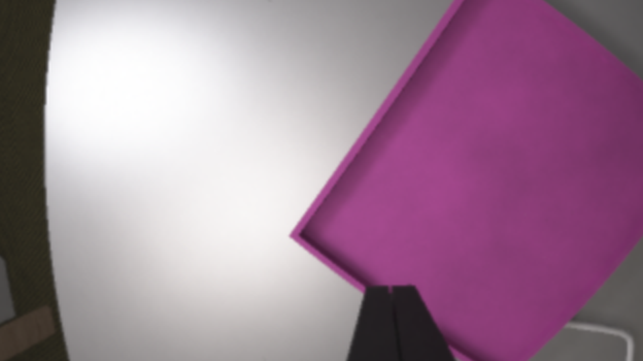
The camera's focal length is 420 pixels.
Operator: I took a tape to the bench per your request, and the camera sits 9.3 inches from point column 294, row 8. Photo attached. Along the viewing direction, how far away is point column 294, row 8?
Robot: 9.3 inches
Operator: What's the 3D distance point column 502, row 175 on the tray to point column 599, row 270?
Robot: 3.5 inches
